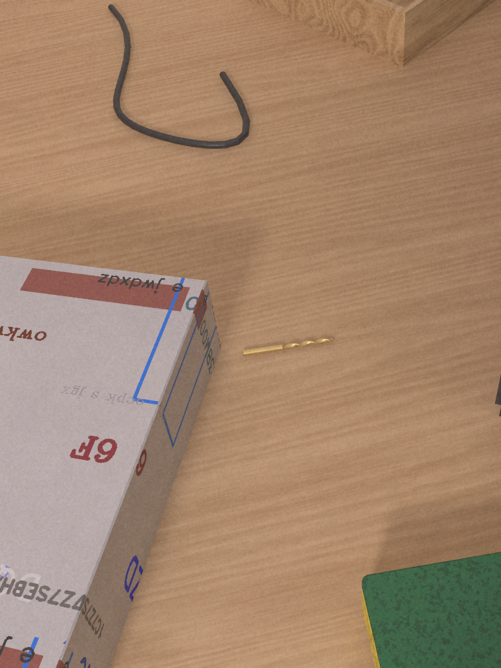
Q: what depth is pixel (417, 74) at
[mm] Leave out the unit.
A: 607
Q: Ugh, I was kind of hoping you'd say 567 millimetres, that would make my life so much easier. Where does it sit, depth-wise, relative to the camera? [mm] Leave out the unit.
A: 607
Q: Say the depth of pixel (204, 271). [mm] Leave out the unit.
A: 505
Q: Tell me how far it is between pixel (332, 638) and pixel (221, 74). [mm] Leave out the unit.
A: 415
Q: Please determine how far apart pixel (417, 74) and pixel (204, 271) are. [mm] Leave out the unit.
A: 230
